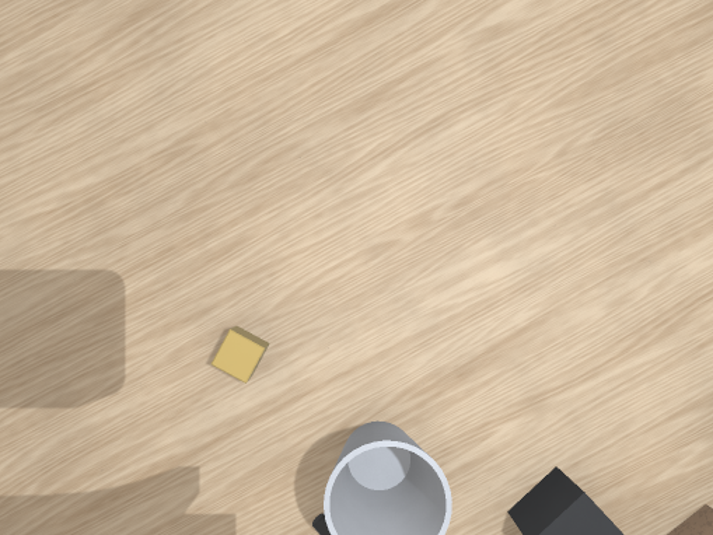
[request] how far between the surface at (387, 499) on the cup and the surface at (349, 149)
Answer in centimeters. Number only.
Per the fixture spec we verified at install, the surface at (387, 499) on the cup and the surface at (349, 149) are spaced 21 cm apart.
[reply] 21
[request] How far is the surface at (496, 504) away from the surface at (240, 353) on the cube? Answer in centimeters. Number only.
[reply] 18.2
